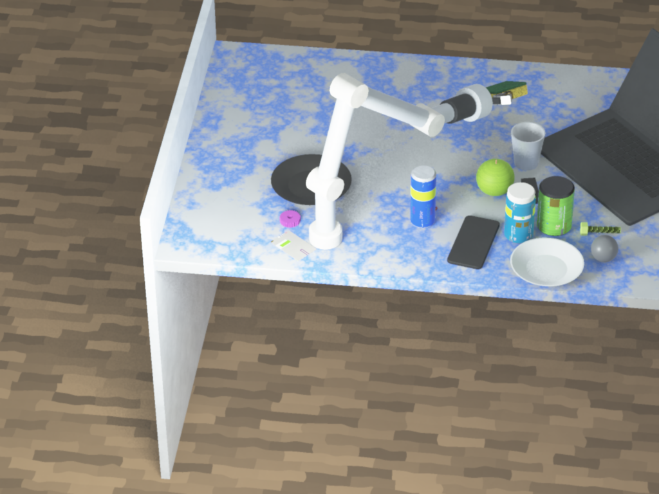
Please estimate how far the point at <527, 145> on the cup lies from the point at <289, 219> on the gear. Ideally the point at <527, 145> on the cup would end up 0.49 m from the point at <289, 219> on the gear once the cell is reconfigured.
0.54 m.
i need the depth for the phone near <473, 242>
4.85 m.
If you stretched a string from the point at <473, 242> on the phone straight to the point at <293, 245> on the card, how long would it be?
0.38 m.
